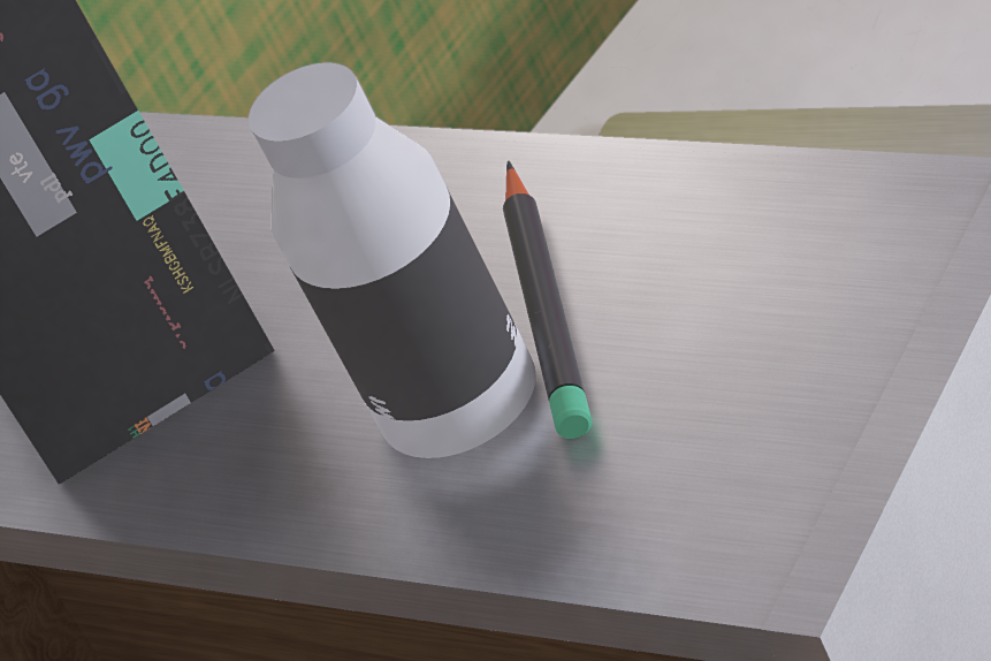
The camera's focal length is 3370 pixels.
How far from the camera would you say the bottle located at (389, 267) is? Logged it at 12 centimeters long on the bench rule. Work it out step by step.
Physical size: about 12.0 cm (your figure)
Opposite edges: (288, 73), (480, 444)
Apparent size = sqrt((480 - 288)^2 + (444 - 73)^2) = 418 px
Distance from the camera = focal length * physical size / apparent size = 3370 * 12.0 / 418 = 96.7 cm
